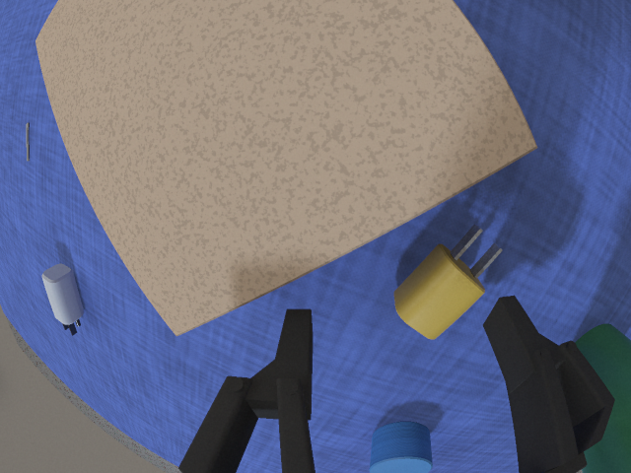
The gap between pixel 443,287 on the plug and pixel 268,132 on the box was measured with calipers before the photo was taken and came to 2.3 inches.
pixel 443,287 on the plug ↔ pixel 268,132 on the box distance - 2.3 inches.
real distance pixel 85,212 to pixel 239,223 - 4.7 inches.
